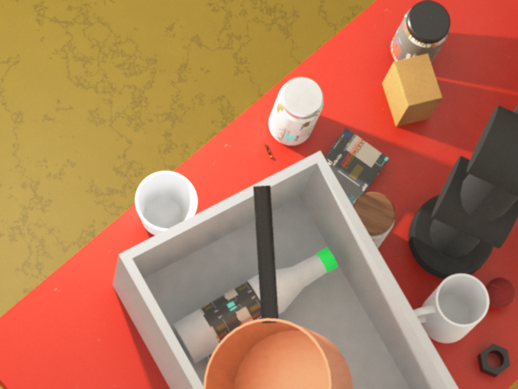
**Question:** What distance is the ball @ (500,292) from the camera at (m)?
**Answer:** Approximately 2.74 meters.

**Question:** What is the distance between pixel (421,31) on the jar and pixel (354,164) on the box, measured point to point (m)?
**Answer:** Approximately 0.21 meters.

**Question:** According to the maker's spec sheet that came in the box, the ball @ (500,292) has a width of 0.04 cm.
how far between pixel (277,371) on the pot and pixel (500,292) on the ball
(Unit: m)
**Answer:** Approximately 0.35 meters.

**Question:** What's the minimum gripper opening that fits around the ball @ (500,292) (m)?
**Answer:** Roughly 0.04 meters. The 0.04 cm figure must have the wrong number or unit.

